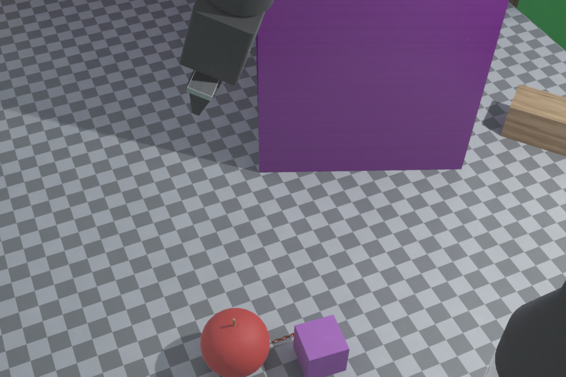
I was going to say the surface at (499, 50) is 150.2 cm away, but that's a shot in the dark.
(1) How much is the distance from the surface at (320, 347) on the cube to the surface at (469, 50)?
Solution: 34.9 cm
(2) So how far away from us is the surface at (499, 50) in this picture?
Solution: 108.4 cm
